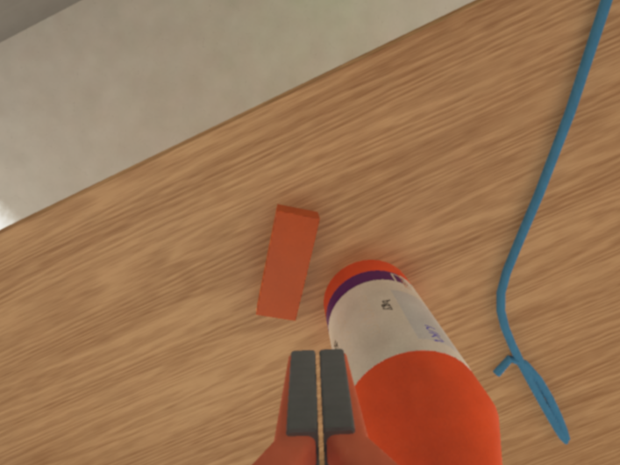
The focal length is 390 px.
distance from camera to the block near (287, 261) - 21 cm
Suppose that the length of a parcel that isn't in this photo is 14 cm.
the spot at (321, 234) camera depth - 22 cm
